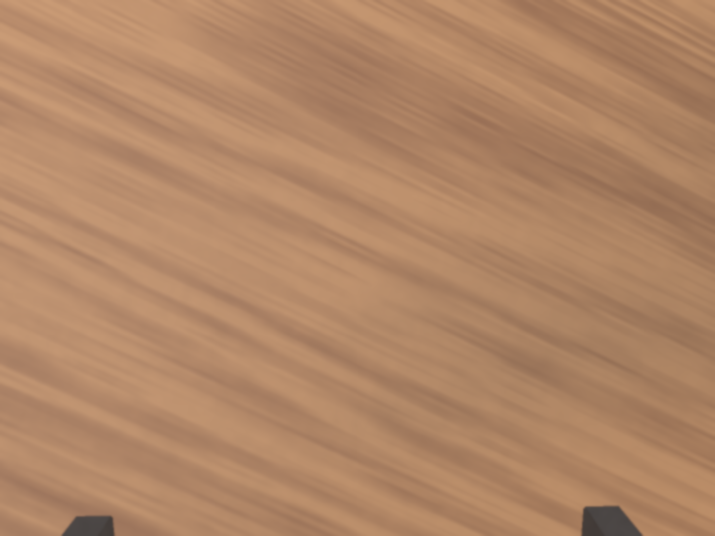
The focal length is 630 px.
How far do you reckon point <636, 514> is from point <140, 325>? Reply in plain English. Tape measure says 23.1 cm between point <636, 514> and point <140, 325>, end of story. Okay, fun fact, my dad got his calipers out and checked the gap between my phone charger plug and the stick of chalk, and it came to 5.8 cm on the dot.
I get 23.1 cm.
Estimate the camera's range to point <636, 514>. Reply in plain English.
The camera is 27.9 cm from point <636, 514>.
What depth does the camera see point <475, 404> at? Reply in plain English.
That's 27.6 cm.
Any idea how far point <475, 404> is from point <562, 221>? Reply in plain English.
It comes to 9.8 cm.
